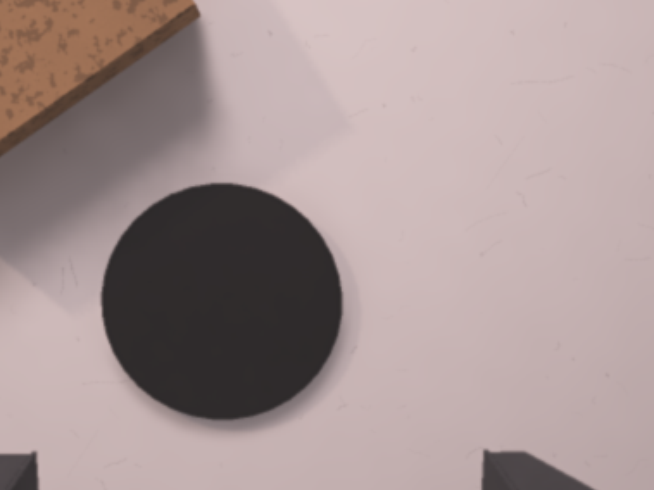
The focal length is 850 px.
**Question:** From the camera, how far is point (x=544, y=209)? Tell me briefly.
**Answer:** Estimated at 0.331 m.

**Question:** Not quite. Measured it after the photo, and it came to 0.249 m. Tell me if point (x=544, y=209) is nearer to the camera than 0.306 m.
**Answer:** Yes

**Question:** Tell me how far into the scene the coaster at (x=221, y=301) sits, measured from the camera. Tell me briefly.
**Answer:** That's 0.241 m.

